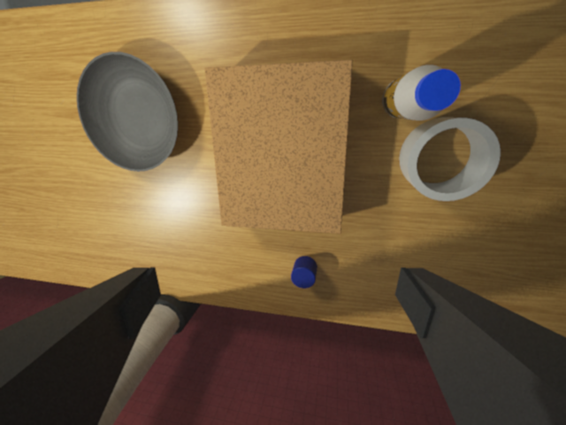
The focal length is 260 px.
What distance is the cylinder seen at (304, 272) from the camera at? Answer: 409 millimeters.
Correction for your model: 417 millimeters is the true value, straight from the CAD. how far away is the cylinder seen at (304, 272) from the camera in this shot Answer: 417 millimeters.
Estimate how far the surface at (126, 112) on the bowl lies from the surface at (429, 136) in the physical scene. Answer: 437 millimeters.
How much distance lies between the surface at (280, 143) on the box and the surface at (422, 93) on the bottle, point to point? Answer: 161 millimeters.
